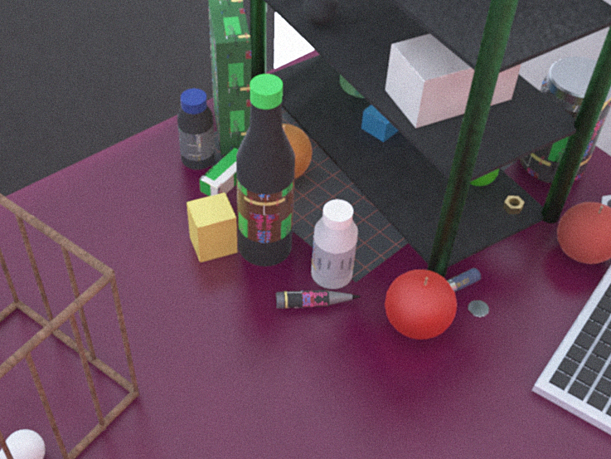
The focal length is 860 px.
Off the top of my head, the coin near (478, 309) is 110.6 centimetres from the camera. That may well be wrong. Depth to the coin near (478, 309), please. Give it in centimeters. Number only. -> 93
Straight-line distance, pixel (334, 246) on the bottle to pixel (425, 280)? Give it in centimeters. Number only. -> 9.8
